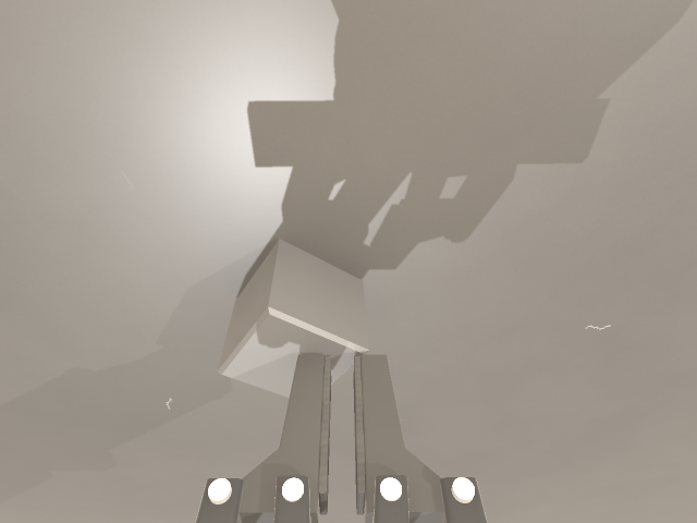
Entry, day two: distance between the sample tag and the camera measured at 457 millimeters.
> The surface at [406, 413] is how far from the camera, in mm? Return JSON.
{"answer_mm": 204}
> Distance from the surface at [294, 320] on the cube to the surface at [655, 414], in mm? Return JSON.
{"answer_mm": 206}
